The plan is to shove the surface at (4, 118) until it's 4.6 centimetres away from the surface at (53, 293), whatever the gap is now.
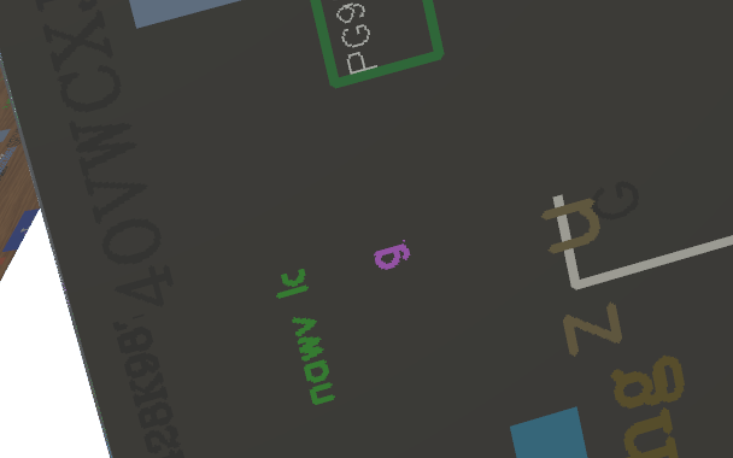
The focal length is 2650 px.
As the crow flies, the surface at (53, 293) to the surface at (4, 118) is 252.3 centimetres.
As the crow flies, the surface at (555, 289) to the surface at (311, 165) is 2.9 centimetres.
